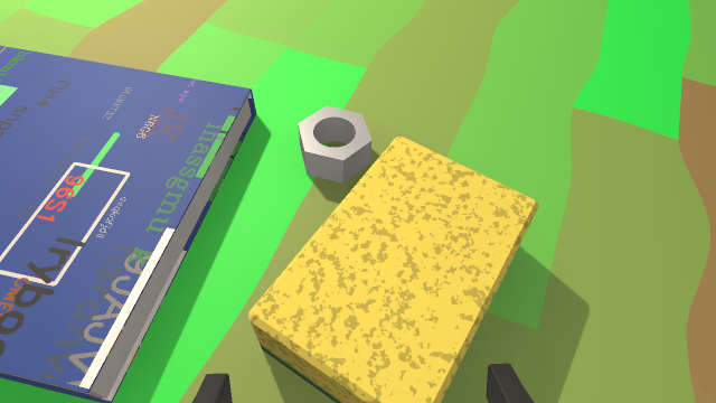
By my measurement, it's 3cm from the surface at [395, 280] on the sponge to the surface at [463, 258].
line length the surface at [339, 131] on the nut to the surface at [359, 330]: 13cm
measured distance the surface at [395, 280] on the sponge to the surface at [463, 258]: 3cm
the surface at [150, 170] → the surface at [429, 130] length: 16cm
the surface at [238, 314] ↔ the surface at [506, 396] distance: 12cm
